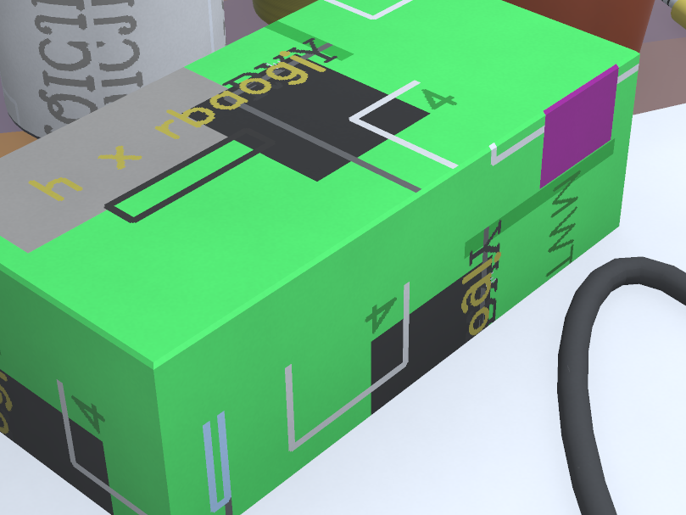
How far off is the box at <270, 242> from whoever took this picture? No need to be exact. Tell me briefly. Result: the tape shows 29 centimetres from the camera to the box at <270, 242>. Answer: 29 centimetres.
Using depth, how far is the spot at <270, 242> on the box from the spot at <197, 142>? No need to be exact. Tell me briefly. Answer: Straight line: 4 centimetres.
